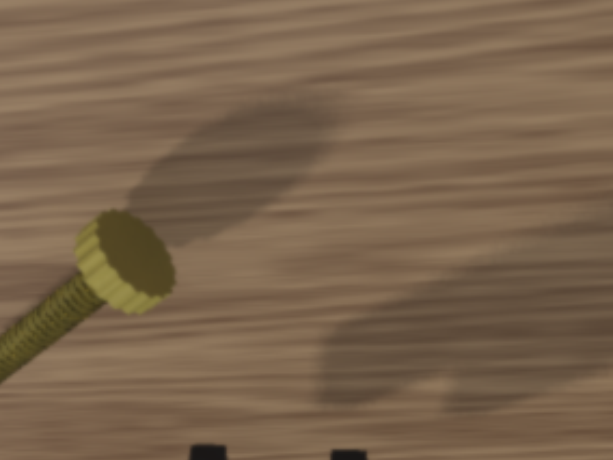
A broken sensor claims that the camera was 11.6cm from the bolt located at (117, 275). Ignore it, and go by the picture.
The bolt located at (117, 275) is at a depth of 8cm.
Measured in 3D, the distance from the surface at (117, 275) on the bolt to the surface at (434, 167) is 3.7cm.
